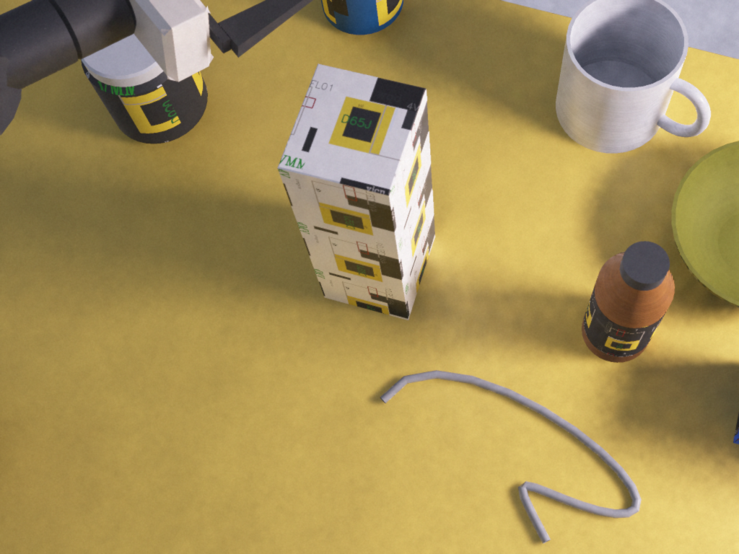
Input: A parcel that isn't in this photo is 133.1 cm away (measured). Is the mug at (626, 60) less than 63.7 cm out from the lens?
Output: no
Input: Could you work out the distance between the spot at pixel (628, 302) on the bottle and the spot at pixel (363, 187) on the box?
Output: ~20.6 cm
